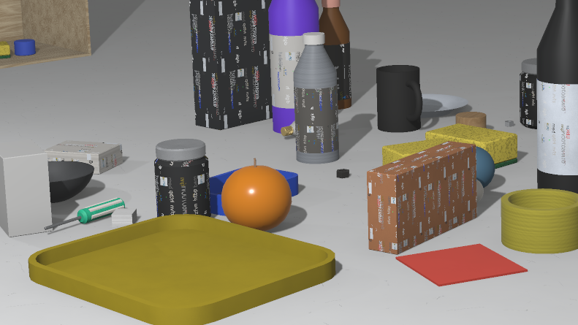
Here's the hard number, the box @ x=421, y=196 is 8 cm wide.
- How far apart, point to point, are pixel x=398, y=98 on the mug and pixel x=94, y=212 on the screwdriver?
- Around 49 cm.
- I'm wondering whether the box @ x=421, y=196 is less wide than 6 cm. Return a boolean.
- False
